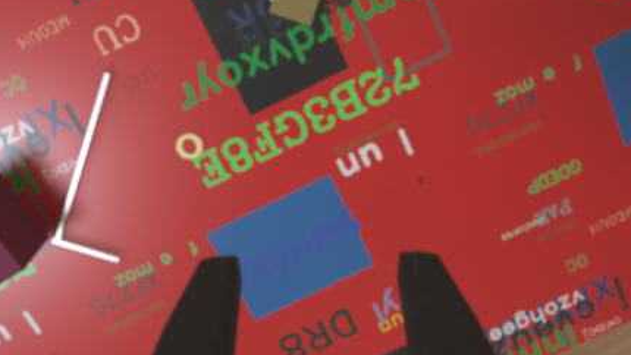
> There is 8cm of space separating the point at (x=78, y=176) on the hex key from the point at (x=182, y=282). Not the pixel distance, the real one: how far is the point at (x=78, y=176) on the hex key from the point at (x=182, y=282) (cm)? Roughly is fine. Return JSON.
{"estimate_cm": 8}
